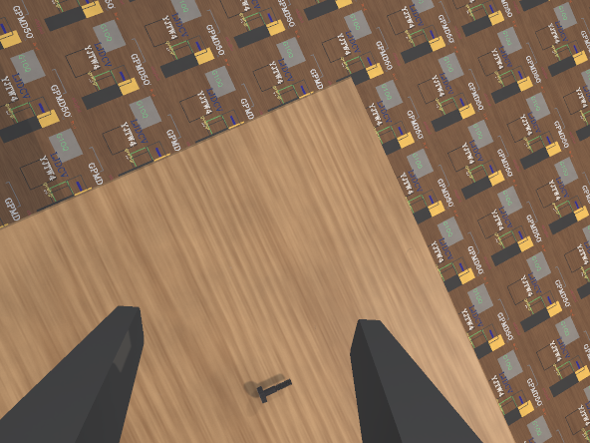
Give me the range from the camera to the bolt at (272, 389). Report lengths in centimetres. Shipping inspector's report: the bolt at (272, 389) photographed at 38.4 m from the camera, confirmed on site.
About 38.4 centimetres, going by the photo. Is 38.4 m a typo?
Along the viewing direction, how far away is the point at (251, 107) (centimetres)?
around 131.8 centimetres
